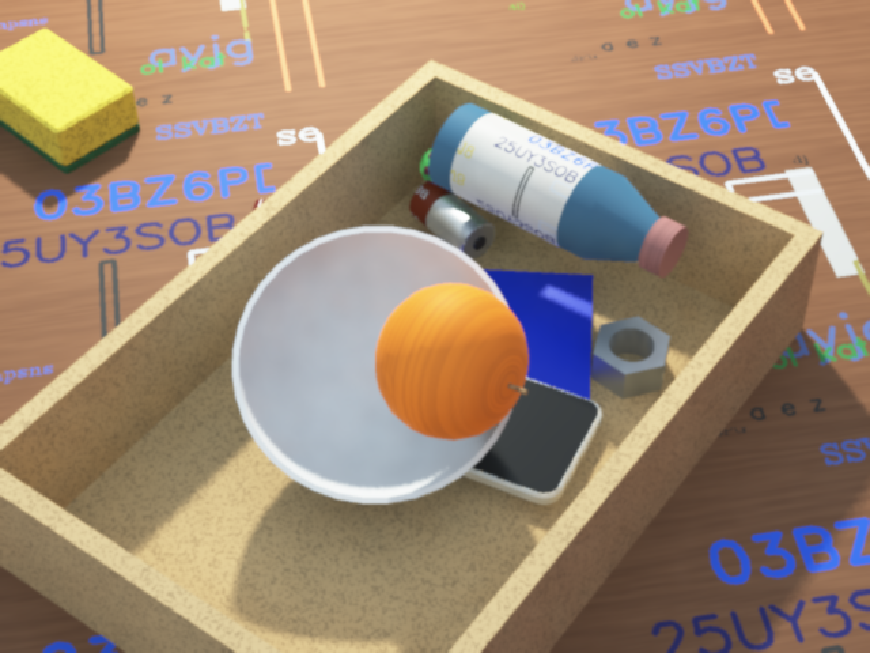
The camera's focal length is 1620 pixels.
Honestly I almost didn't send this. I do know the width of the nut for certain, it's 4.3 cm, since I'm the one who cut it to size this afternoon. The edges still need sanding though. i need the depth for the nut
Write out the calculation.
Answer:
Physical span = 4.3 cm (given)
Edge pixels: (594, 350), (664, 364)
Span in pixels = sqrt((664 - 594)^2 + (364 - 350)^2) = 71 px
Distance from the camera = focal length * physical span / span in pixels = 1620 * 4.3 / 71 = 98.1 cm
